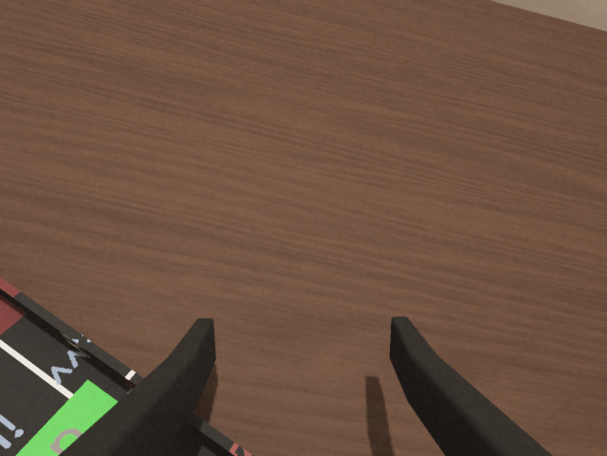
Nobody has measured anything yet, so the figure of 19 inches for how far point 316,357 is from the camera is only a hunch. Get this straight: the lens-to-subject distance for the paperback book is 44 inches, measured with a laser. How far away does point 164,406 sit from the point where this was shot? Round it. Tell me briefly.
About 3 inches from the camera.
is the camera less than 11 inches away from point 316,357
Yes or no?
yes
